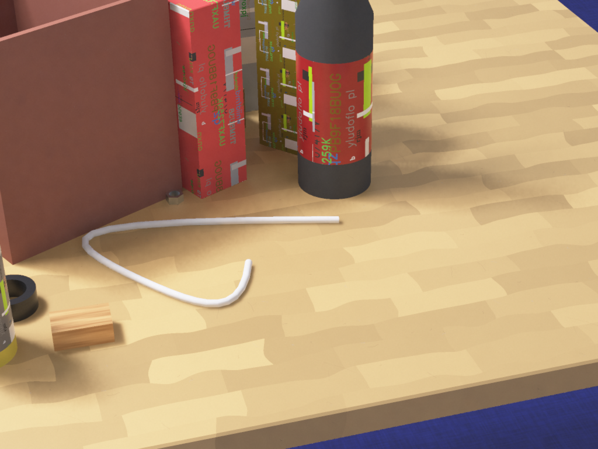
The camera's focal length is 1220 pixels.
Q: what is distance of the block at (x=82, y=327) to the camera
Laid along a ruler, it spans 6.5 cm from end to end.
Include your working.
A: Physical size ≈ 6.5 cm (given)
Edges: (51, 331), (112, 322)
Size in pixels = √((112 - 51)² + (331 - 322)²) = 62 px
Depth = focal length · physical size / size in pixels = 1220 · 6.5 / 62 = 127.9 cm
